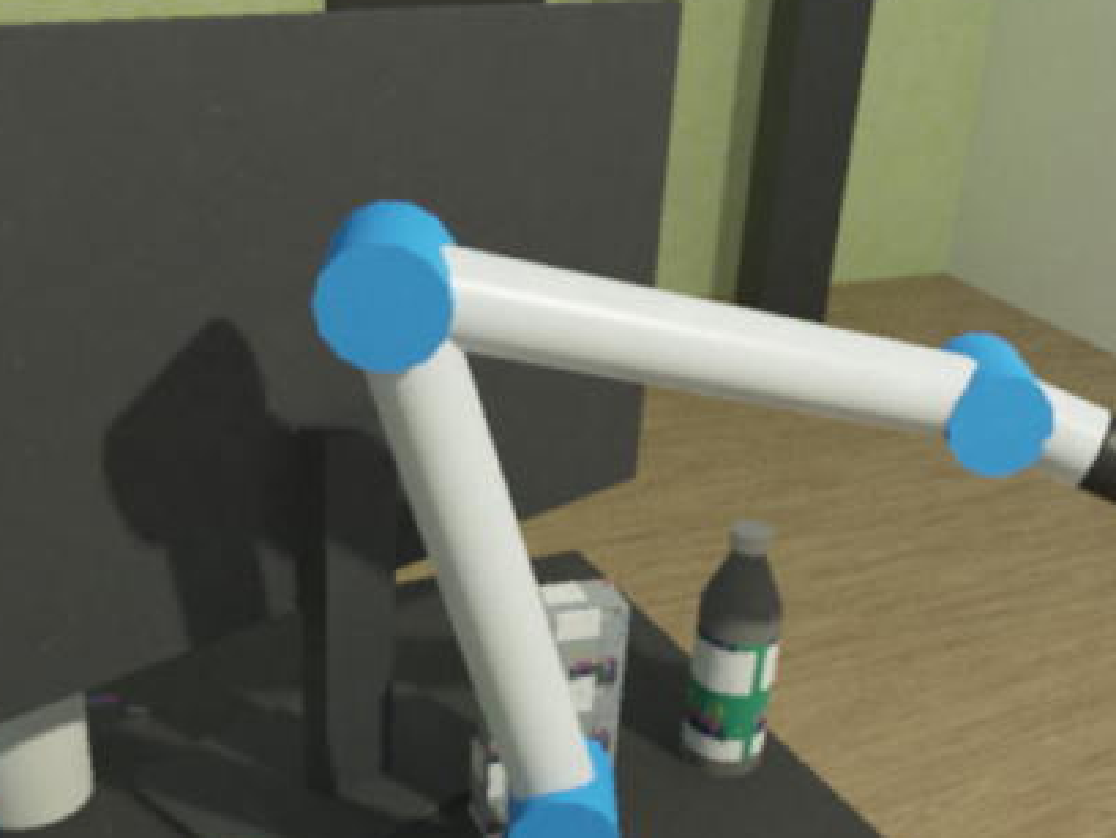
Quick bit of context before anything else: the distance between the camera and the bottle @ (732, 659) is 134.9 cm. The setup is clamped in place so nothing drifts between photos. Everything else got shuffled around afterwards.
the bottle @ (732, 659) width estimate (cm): 7.5
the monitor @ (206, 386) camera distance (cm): 106.4
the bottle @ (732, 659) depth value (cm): 134.9
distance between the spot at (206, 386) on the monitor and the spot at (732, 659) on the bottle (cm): 50.1
